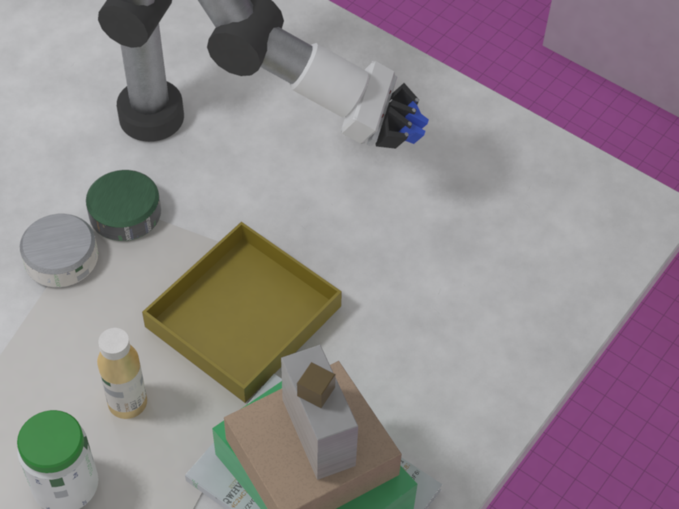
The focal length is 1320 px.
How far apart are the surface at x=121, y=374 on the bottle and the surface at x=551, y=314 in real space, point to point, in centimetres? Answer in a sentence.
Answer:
In the real scene, the surface at x=121, y=374 on the bottle and the surface at x=551, y=314 are separated by 49.2 centimeters, point to point.
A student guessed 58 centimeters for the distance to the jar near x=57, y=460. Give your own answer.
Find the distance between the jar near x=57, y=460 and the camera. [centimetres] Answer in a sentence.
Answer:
In camera coordinates, the jar near x=57, y=460 has a depth of 126.1 centimeters.
